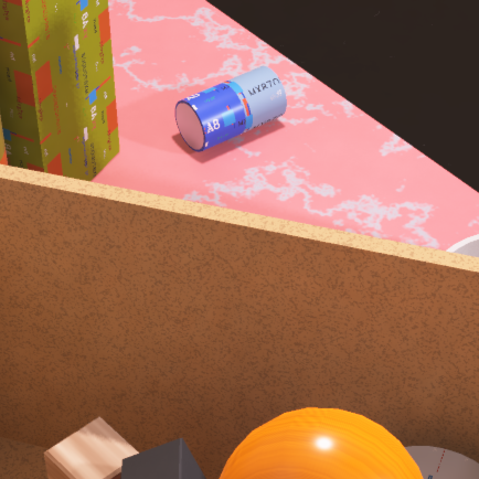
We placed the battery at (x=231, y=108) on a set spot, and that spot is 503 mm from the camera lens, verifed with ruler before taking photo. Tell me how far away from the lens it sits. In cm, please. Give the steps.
Distance = 50.3 cm (your figure)
There's nothing to calculate: the depth is 50.3 cm.
